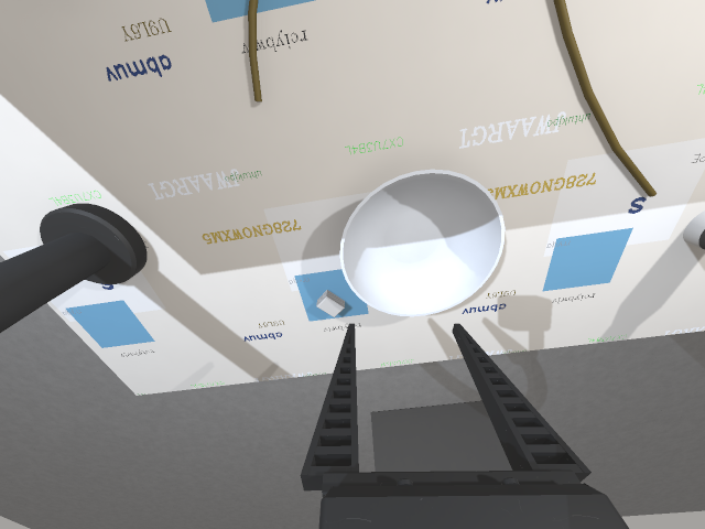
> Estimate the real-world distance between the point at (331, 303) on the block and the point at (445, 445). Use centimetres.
183.7 cm
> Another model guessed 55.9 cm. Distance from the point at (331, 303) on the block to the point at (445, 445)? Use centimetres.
183.7 cm
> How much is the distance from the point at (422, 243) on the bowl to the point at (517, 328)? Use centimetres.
20.5 cm
